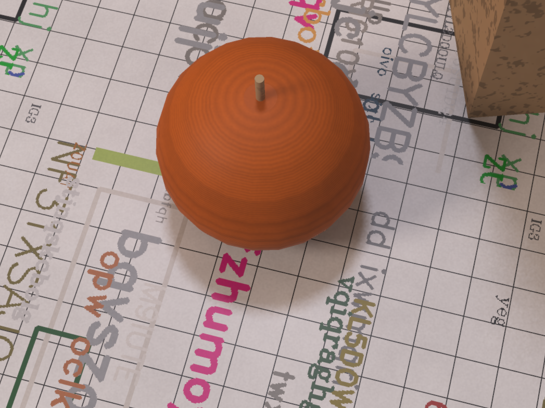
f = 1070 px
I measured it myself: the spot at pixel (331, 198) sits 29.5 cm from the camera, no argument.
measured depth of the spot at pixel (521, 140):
34.5 cm
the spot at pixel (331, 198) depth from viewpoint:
29.5 cm
